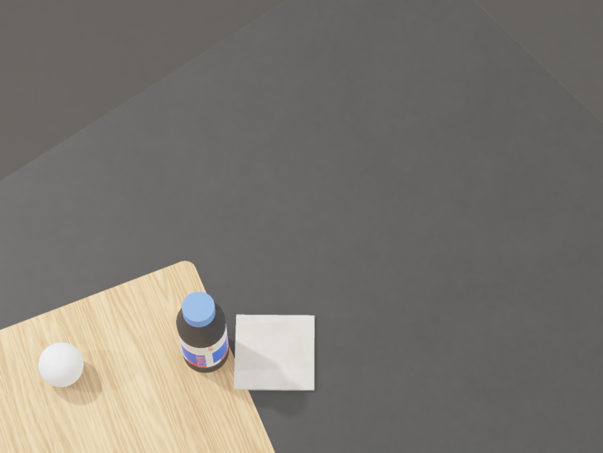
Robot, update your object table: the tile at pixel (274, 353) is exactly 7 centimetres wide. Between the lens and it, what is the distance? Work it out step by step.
Real size = 7.0 cm, as given
Edges: (235, 352), (314, 352)
Size in pixels = 314 - 235 = 79 px
Focal length ≈ 1260 px
Depth = focal length · real size / size in pixels = 1260 · 7.0 / 79 = 111.6 cm
